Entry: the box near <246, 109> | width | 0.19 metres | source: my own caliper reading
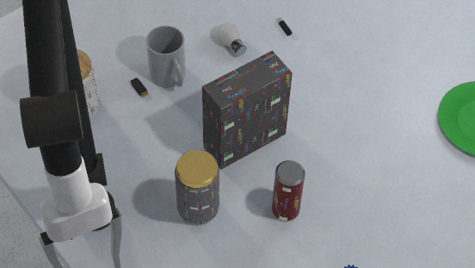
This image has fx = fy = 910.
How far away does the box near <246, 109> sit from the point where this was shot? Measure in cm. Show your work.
True size ≈ 19.0 cm (from the question)
Opposite edges: (203, 132), (290, 85)
Size in pixels = √((290 - 203)² + (132 - 85)²) = 99 px
Distance = focal length × true size / size in pixels = 910 × 19.0 / 99 = 174.6 cm
